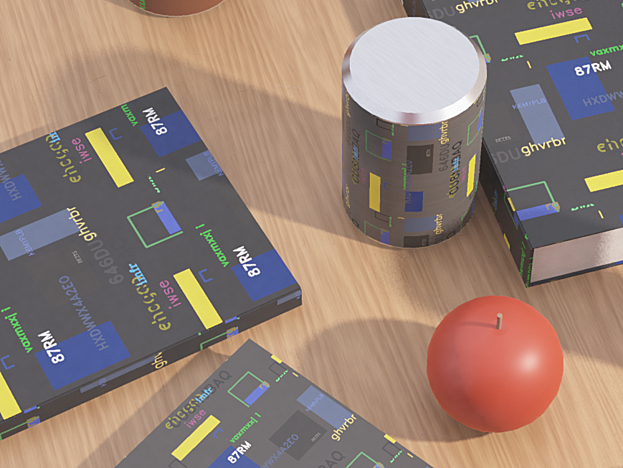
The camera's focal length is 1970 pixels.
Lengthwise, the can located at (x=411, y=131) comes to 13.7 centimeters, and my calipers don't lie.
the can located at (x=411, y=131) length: 13.7 centimeters
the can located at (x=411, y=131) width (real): 7.9 centimeters
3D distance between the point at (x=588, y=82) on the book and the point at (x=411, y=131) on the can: 16.6 centimeters
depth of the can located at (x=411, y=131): 107.2 centimeters
